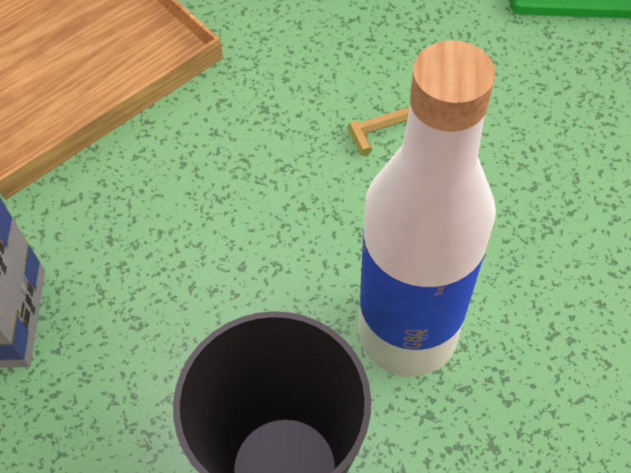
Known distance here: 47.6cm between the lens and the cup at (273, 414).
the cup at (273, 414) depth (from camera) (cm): 47.6
